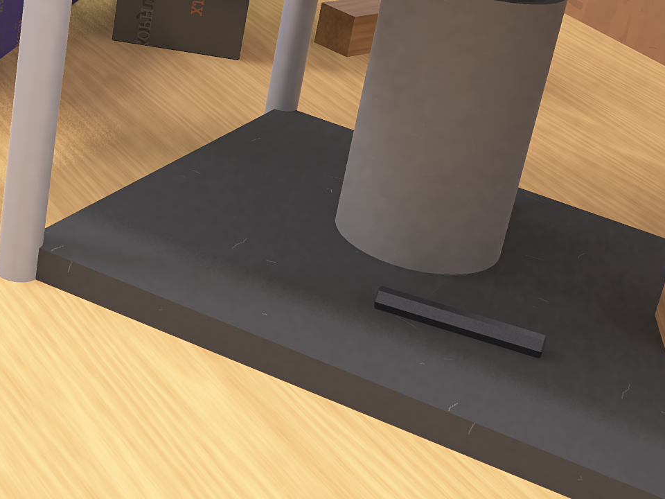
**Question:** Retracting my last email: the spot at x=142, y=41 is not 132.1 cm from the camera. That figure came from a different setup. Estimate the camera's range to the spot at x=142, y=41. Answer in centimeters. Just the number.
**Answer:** 81.2

